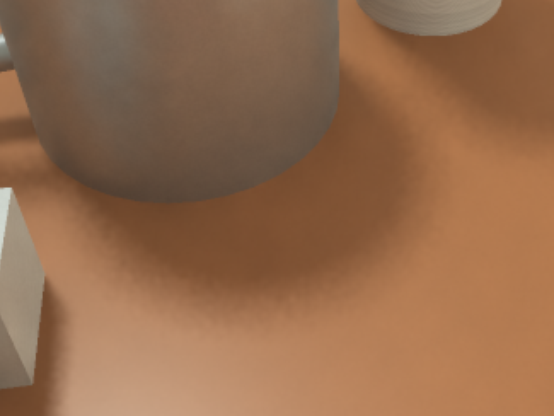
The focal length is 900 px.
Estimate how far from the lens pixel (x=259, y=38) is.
20.4cm
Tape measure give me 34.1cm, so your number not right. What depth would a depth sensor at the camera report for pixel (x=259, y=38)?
34.1cm
